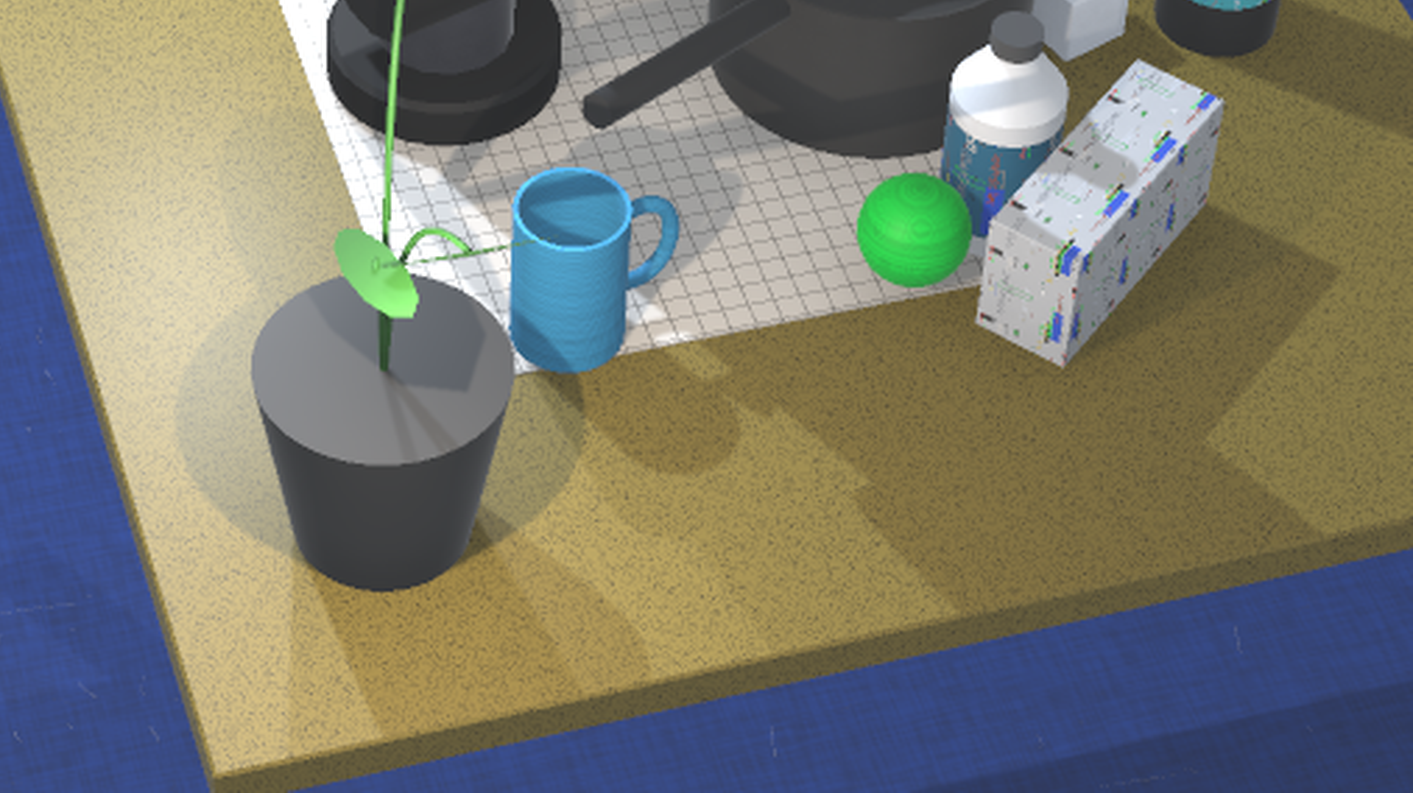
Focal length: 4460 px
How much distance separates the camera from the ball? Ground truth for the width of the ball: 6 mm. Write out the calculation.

6 mm can't be right, so I'll go by the picture.
Physical size ≈ 6.4 cm
Edge pixels: (858, 230), (970, 230)
Apparent size = 970 - 858 = 112 px
Distance from the camera = focal length * physical size / apparent size = 4460 * 6.4 / 112 = 254.9 cm
